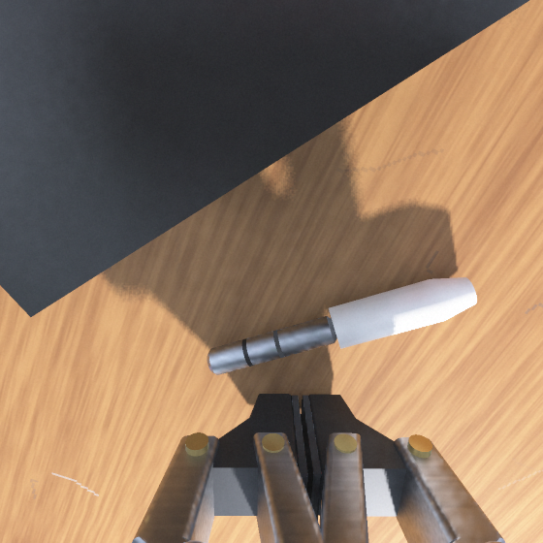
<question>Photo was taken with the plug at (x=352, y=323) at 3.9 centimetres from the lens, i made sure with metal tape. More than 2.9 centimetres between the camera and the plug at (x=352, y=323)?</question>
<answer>yes</answer>
